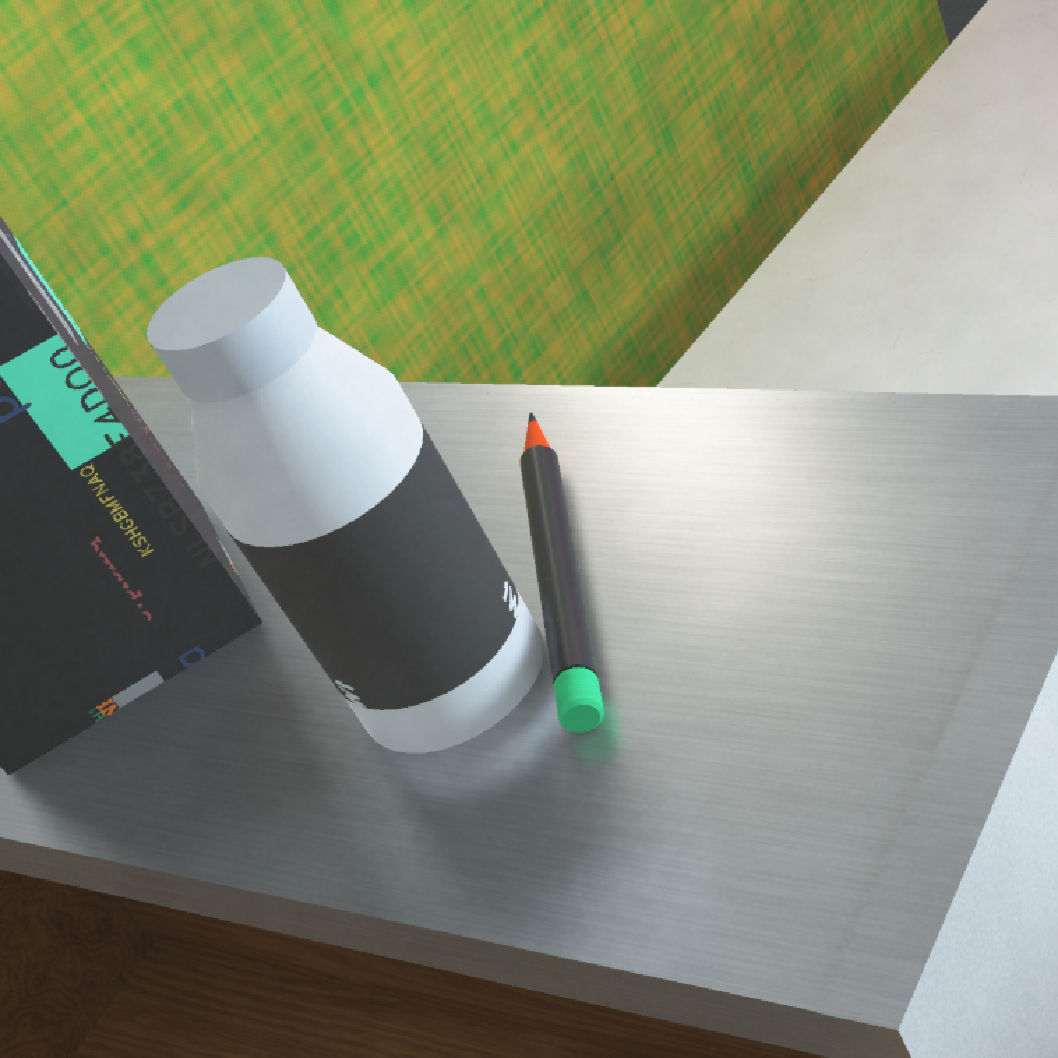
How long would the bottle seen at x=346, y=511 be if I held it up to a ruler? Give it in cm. Roughly 11.6cm.
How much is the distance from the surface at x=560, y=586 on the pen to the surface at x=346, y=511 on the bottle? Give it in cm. Roughly 6.9cm.
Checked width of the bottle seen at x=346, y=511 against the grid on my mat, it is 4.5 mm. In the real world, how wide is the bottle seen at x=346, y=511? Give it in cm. 4.5 mm can't be right. It looks like about 4.5cm.
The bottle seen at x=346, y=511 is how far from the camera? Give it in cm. Roughly 37cm.
